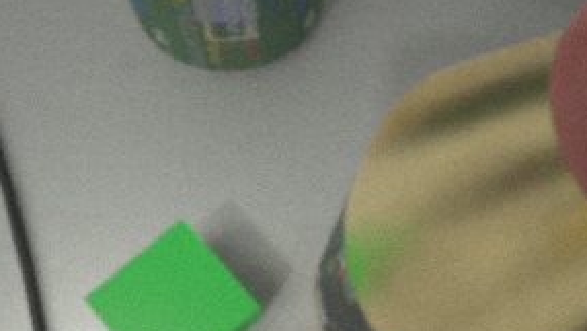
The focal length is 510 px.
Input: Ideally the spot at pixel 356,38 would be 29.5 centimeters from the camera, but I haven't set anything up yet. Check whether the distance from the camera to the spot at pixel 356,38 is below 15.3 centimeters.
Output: no
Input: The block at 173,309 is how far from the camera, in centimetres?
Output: 13.2
